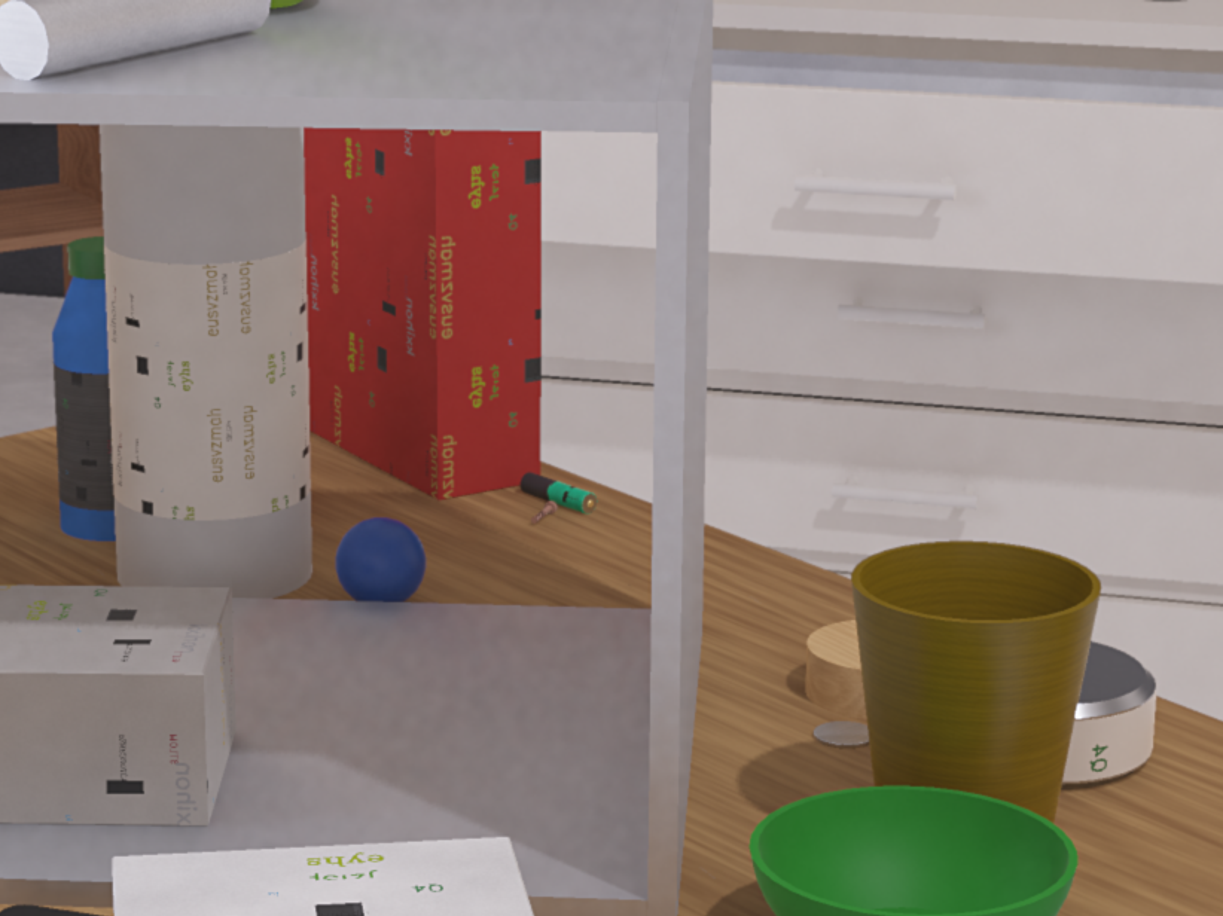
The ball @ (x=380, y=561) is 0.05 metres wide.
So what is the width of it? 0.05 metres
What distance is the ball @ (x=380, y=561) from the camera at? 1.97 metres
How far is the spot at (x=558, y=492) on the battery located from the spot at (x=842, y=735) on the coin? 0.41 metres
